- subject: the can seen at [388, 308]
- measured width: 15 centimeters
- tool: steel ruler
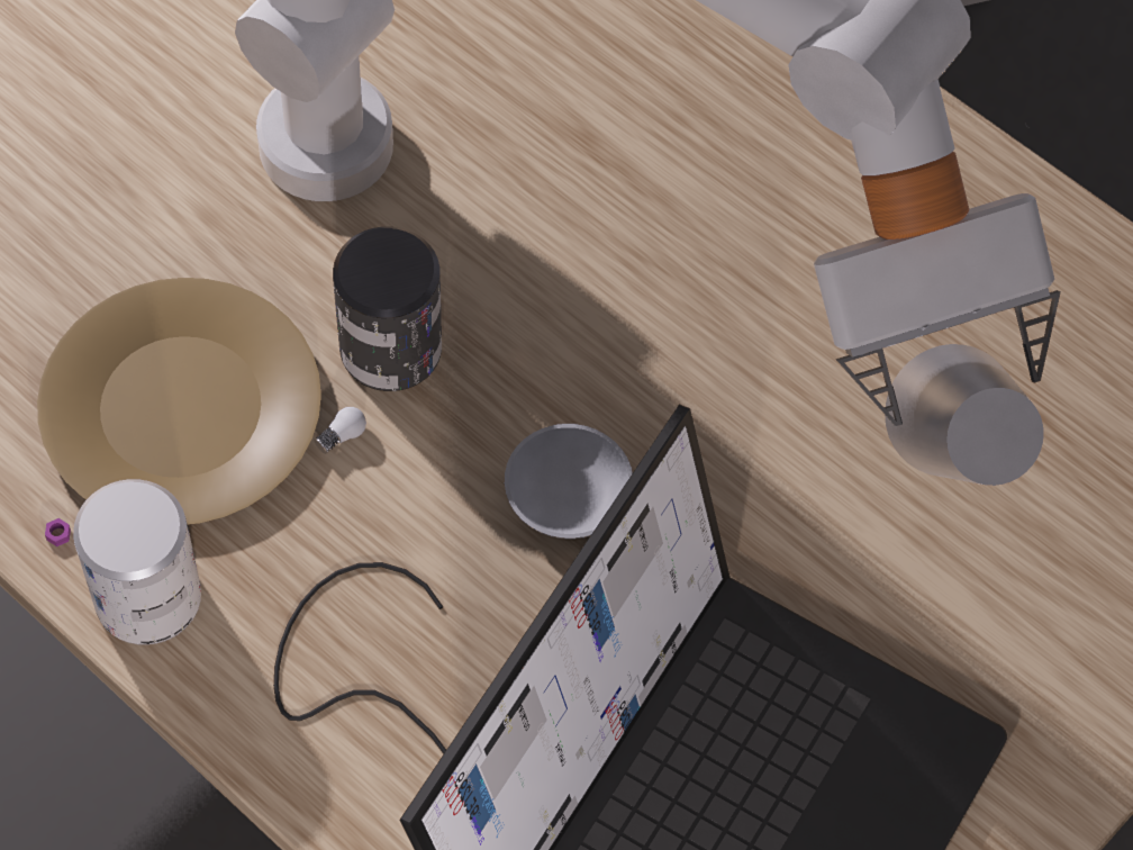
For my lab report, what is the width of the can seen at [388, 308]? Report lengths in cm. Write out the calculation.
Real size ≈ 15.0 cm (as stated)
There's nothing to calculate: the width is 15.0 cm.
